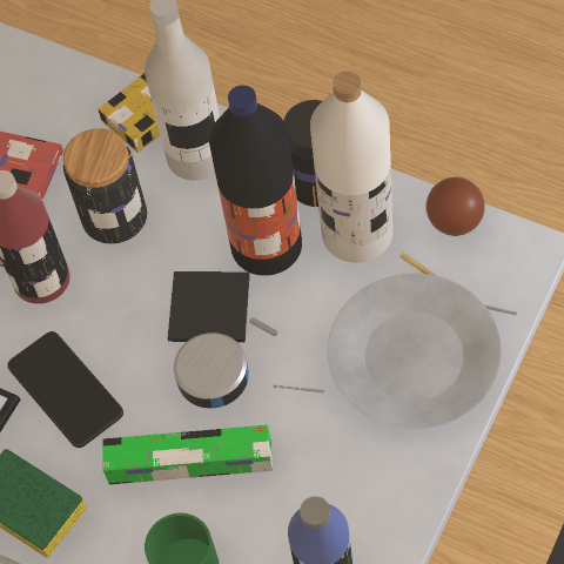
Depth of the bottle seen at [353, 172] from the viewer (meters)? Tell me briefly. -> 1.83 m.
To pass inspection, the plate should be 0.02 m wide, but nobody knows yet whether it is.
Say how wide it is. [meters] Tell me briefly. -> roughly 0.2 m
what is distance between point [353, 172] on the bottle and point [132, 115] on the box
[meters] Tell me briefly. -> Straight line: 0.39 m.
